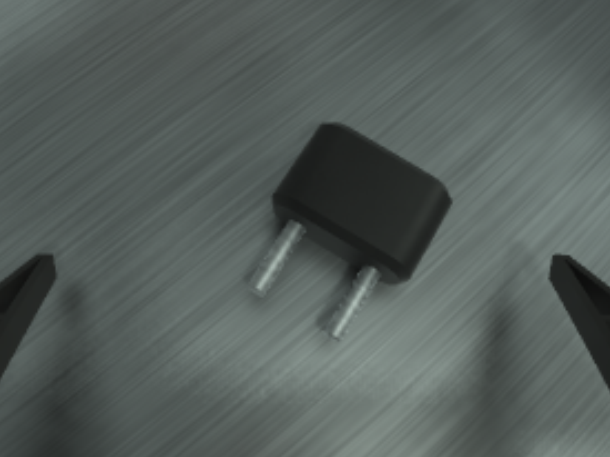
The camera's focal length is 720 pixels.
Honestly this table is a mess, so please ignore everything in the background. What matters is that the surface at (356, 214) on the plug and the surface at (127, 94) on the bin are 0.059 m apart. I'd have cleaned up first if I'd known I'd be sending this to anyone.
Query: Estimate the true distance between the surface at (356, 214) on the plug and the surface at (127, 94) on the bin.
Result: 0.059 m.
